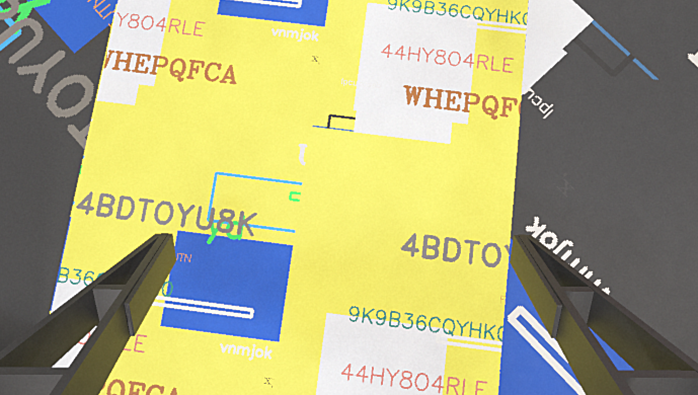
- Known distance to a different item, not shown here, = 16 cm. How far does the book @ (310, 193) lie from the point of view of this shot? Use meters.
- It's roughly 0.209 m from the lens.
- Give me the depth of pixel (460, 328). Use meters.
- Approximately 0.2 m.
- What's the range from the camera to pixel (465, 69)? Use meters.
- About 0.218 m from the camera.
